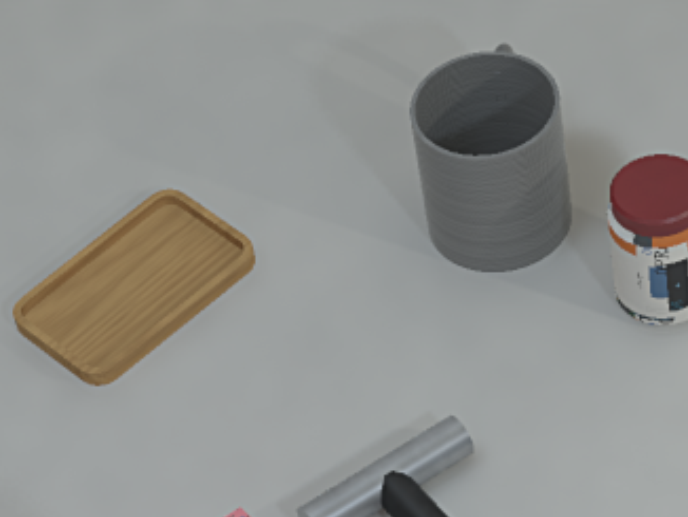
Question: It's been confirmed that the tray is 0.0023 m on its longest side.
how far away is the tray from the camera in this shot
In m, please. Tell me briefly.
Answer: Around 2.12 m.

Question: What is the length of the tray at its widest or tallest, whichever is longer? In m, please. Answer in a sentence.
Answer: That 0.0023 m doesn't fit this picture. I'd estimate 0.15 m.

